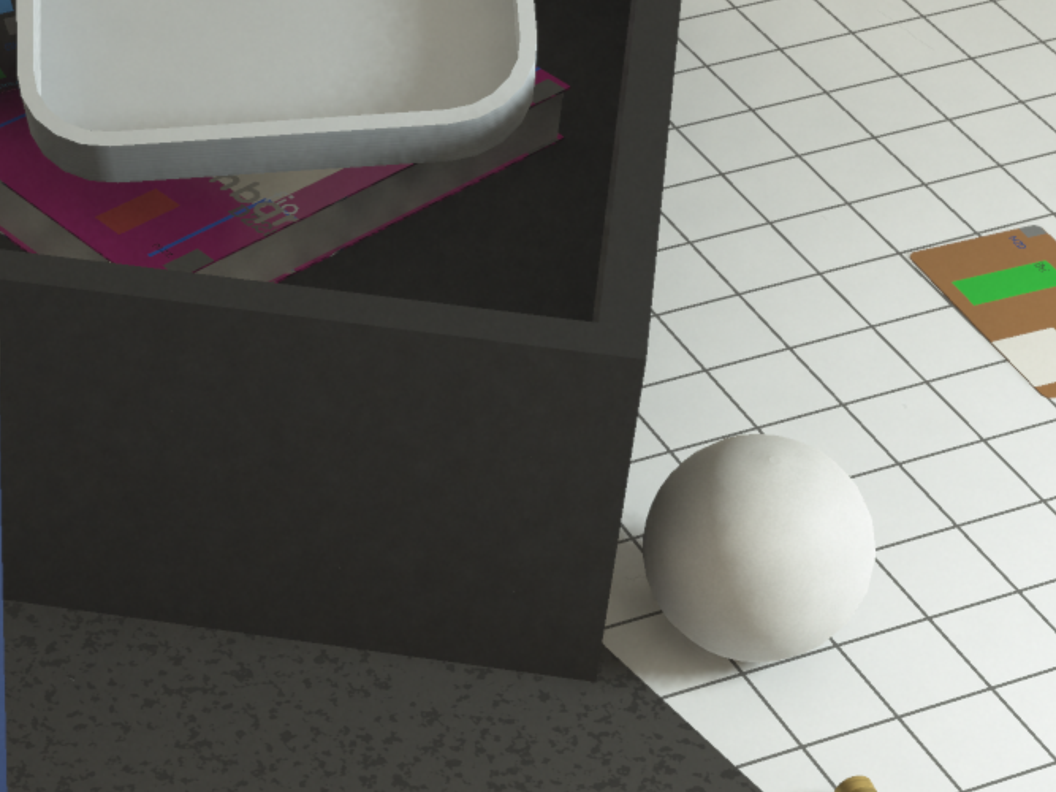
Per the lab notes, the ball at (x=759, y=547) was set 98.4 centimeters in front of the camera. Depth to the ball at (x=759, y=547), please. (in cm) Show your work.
Depth = 98.4 cm (from the question)
No estimate is needed, so the answer is 98.4 cm.
